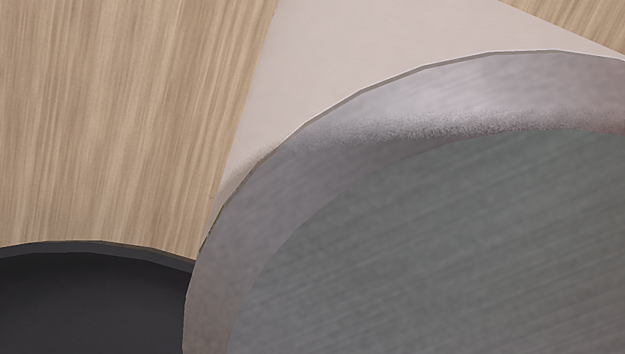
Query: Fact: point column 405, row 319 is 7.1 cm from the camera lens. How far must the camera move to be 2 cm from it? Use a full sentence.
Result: It works out to 5.1 cm.
